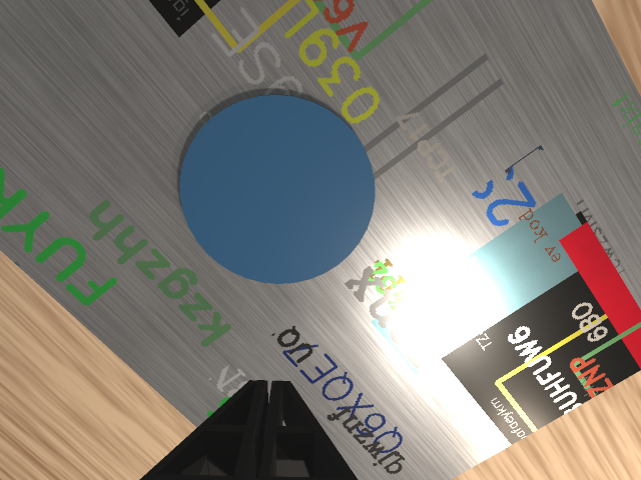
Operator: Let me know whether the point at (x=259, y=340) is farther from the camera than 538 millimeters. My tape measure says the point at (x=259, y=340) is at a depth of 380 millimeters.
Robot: Nope
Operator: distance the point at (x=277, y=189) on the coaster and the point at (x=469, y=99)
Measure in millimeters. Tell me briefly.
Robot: 141 millimeters
